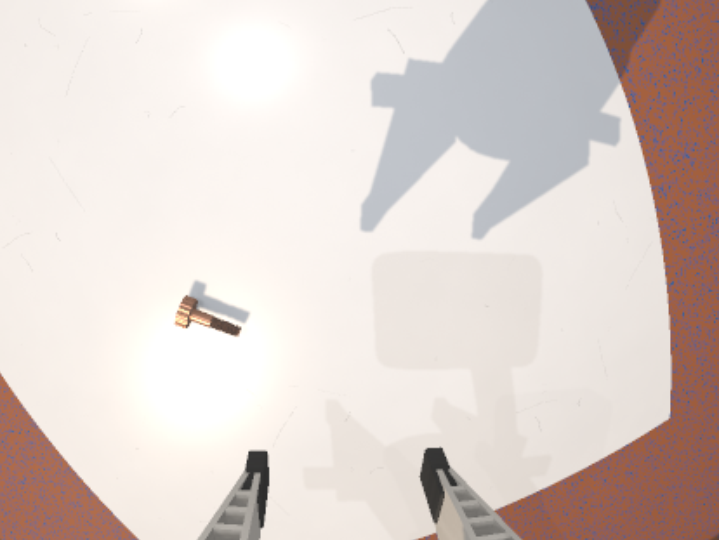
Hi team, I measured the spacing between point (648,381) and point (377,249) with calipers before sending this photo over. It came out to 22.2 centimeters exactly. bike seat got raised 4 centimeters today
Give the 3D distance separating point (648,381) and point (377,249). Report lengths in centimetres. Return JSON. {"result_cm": 22.2}
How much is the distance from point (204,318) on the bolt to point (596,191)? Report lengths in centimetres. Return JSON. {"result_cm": 22.4}
